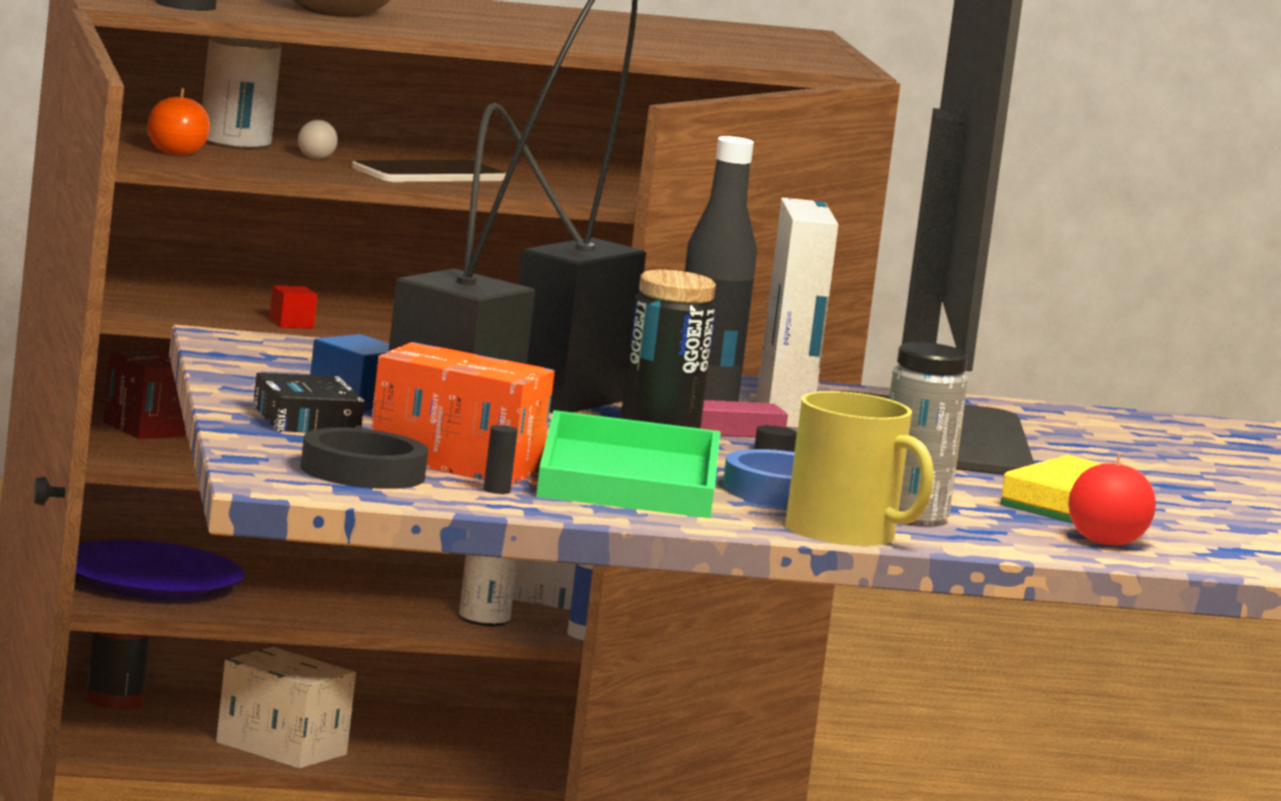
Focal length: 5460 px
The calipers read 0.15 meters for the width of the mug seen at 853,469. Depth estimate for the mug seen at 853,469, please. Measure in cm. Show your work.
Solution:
Actual size = 15.0 cm (your figure)
Edges: (794, 461), (933, 479)
Apparent size = sqrt((933 - 794)**2 + (479 - 461)**2) = 140 px
Distance from the camera = focal length * actual size / apparent size = 5460 * 15.0 / 140 = 585.0 cm
